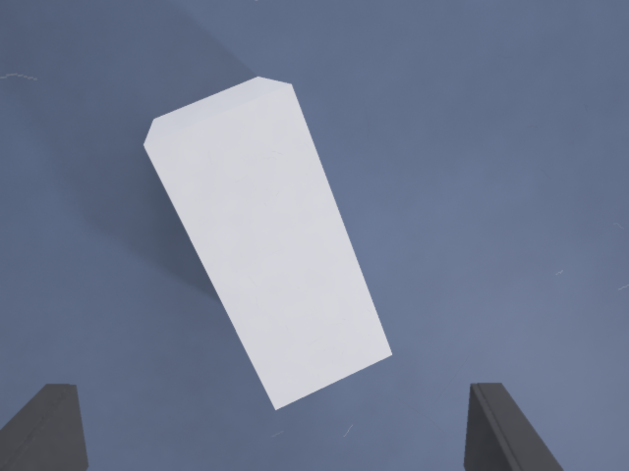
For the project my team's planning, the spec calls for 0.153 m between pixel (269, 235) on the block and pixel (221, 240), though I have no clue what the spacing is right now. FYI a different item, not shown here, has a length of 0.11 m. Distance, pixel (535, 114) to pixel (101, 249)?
The straight-line distance between pixel (535, 114) and pixel (101, 249) is 0.24 m.

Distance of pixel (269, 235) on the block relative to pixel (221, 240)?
From pixel (269, 235) on the block to pixel (221, 240) it is 0.017 m.

